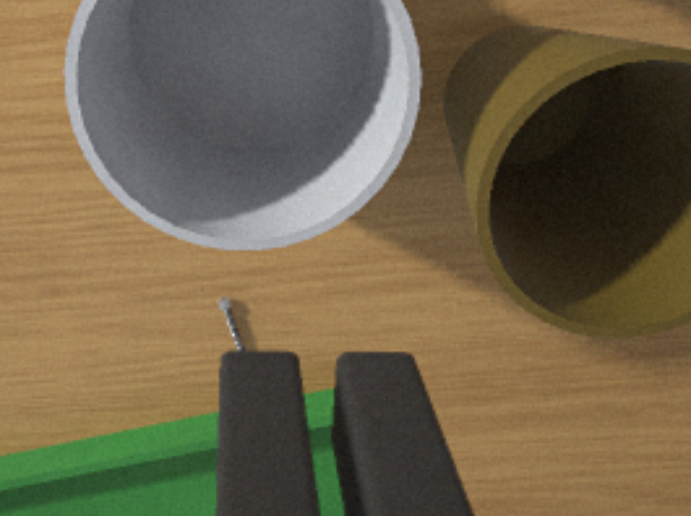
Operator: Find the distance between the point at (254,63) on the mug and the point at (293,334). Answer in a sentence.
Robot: The distance is about 0.11 metres.
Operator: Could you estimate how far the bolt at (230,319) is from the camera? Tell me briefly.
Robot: About 0.302 metres from the camera.
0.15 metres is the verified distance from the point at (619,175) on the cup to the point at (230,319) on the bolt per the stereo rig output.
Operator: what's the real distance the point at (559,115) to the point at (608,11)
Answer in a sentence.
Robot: It comes to 0.039 metres.
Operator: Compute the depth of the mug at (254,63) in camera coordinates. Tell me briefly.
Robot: 0.264 metres from the camera.
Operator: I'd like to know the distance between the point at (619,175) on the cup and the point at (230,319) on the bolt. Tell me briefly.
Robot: According to the information above, 0.15 metres.
